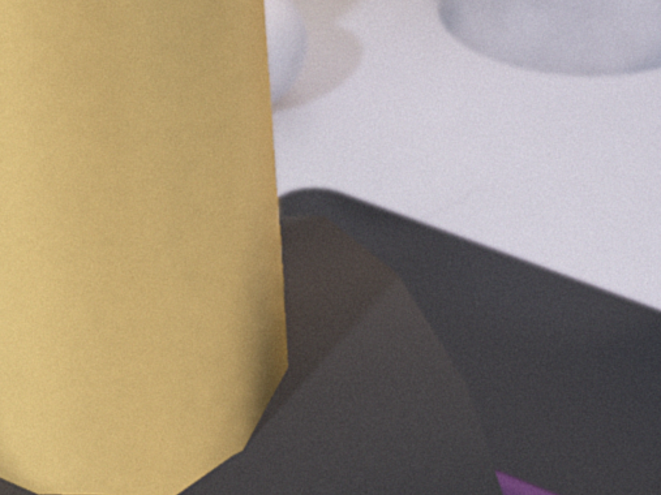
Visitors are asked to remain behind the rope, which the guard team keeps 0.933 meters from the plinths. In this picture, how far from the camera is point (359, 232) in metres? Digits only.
0.95
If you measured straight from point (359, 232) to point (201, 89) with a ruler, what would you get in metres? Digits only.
0.391
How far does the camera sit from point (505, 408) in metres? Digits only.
0.887
